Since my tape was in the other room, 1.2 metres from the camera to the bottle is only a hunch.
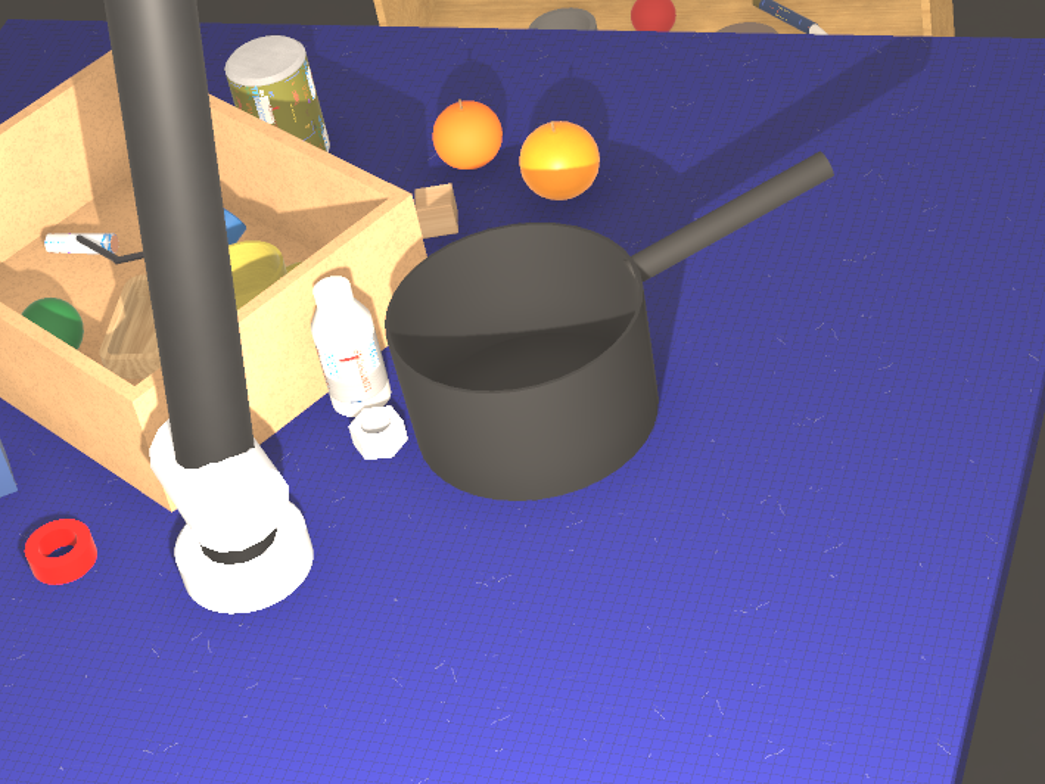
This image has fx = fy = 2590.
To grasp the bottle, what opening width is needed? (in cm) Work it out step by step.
Depth ≈ 205.5 cm
Edges: (319, 353), (377, 336)
Size in pixels = √((377 − 319)² + (353 − 336)²) = 60 px
Actual size = depth × size in pixels ÷ focal length = 205.5 × 60 ÷ 2590 = 4.8 cm
